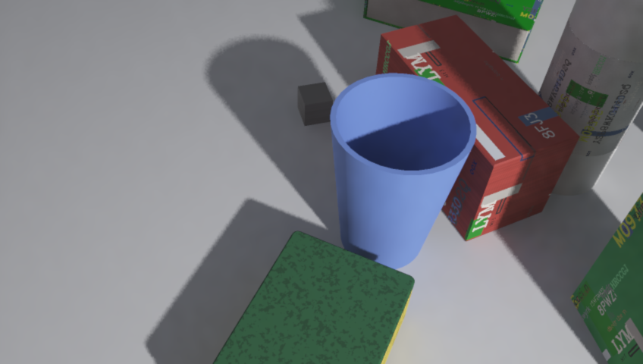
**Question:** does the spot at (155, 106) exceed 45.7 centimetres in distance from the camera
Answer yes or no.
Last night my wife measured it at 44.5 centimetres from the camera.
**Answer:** No

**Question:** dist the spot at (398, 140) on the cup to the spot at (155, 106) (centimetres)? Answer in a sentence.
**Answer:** A straight line from the spot at (398, 140) on the cup to the spot at (155, 106) would be 19.2 centimetres long.

